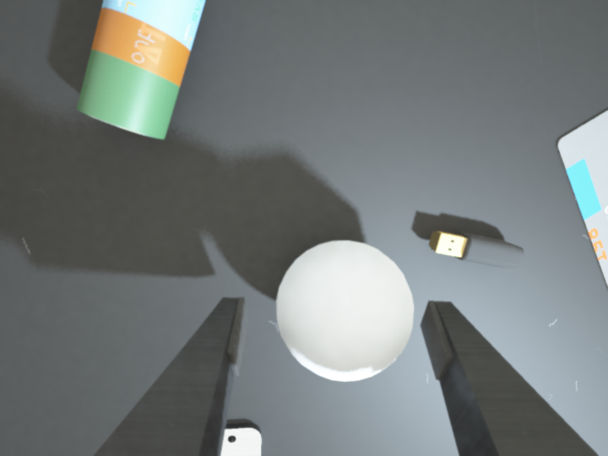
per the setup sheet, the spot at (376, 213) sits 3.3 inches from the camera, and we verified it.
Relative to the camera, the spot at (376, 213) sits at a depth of 3.3 inches.
